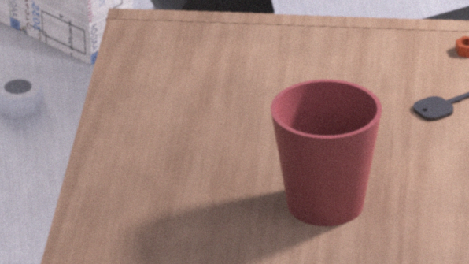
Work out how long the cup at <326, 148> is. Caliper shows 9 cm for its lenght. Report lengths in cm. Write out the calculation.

Actual span = 9.0 cm (your figure)
No estimate is needed, so the answer is 9.0 cm.
